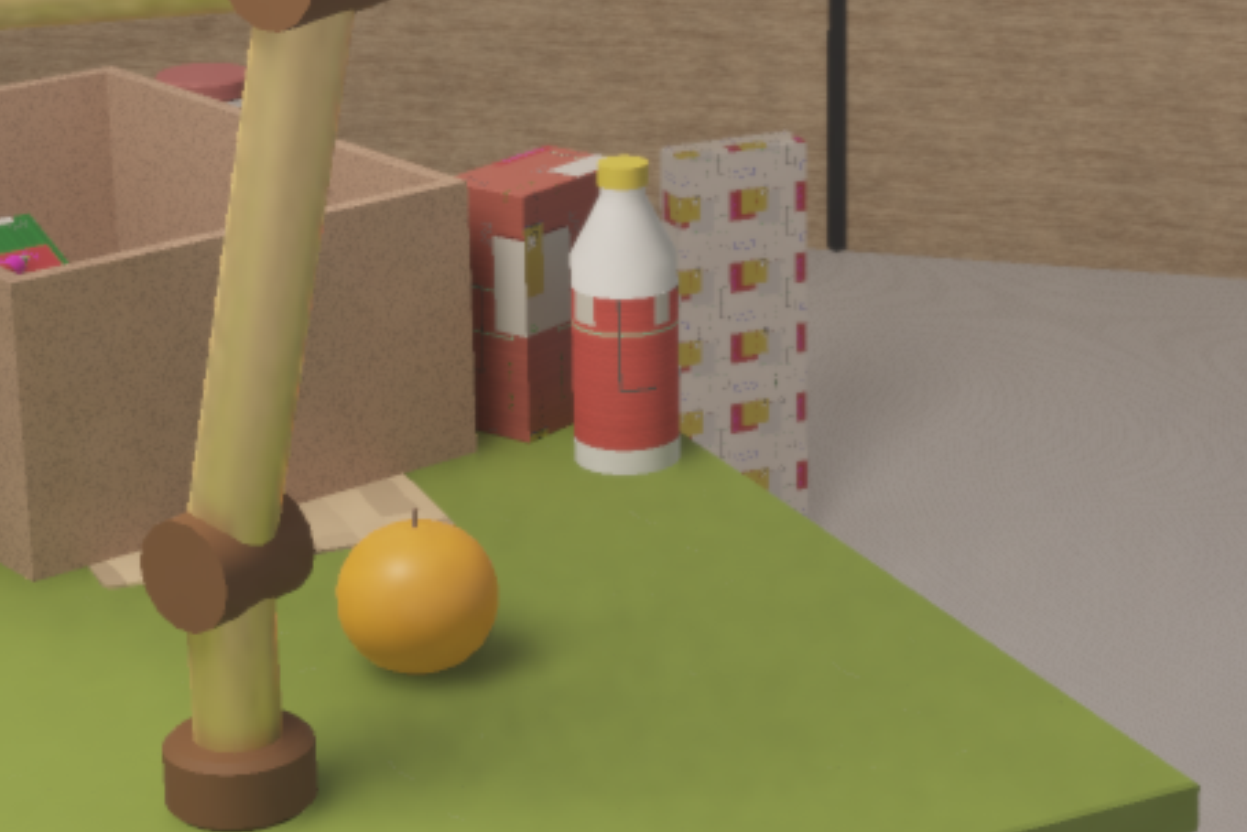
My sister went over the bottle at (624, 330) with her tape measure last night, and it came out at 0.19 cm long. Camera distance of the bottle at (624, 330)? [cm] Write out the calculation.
0.19 cm can't be right, so I'll go by the picture.
True span ≈ 19.0 cm
Endpoints: (622, 157), (627, 473)
Span in pixels = sqrt((627 - 622)^2 + (473 - 157)^2) = 316 px
Focal length ≈ 3180 px
Distance from the camera = focal length * true span / span in pixels = 3180 * 19.0 / 316 = 191.2 cm
